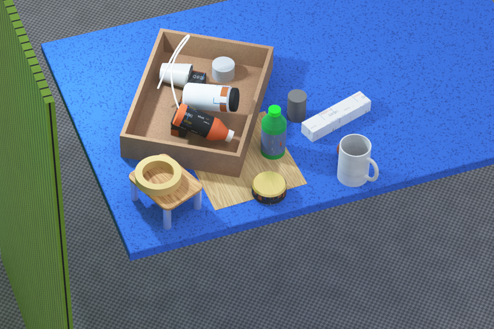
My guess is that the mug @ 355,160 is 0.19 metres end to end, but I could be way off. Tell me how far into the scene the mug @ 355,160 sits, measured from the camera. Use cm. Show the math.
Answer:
Real span ≈ 12.7 cm
Edge pixels: (357, 134), (357, 186)
Span in pixels = 186 - 134 = 52 px
Focal length ≈ 1760 px
Depth = focal length × real span / span in pixels = 1760 × 12.7 / 52 = 429.8 cm
